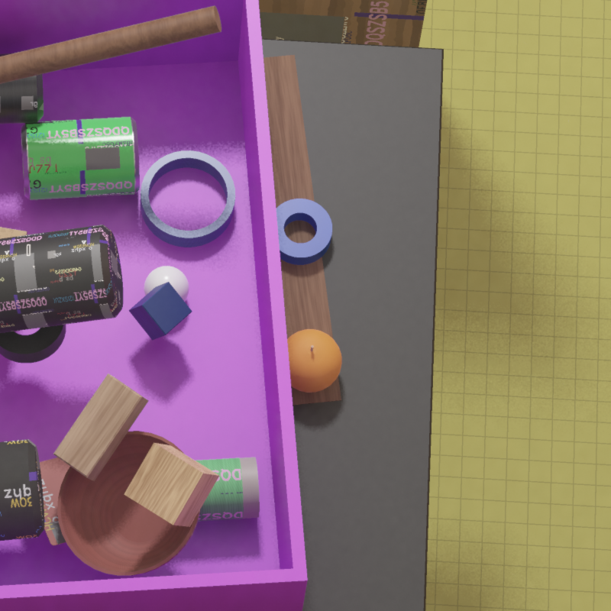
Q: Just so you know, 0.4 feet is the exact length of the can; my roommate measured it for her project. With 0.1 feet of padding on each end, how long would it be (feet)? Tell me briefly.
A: Going by the figure you gave, it's 0.6 feet.
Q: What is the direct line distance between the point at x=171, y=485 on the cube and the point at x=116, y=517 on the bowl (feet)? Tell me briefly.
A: Straight line: 0.5 feet.
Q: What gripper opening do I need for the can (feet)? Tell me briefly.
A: 0.3 feet
